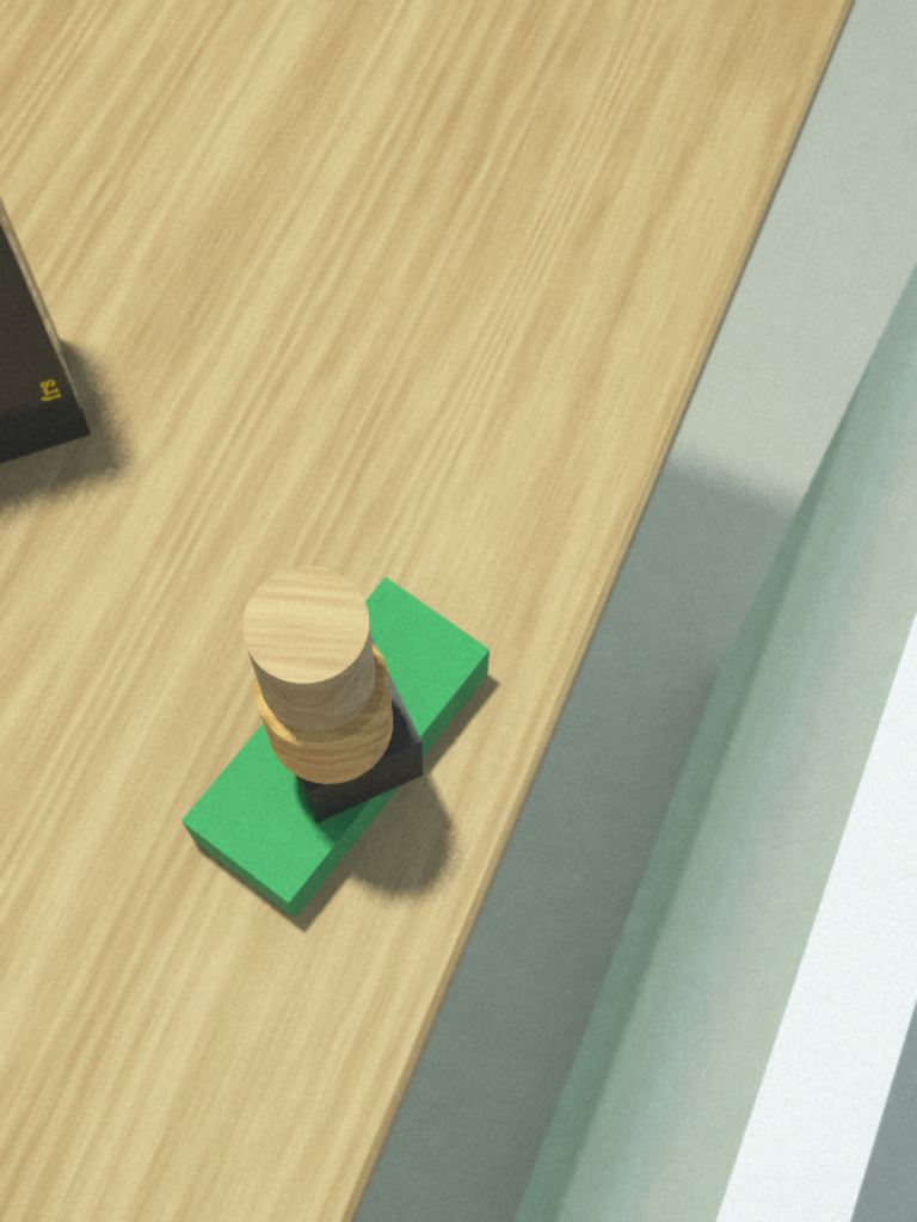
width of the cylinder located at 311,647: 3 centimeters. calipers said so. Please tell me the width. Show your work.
Physical size ≈ 3.0 cm (given)
Answer: 3.0 cm
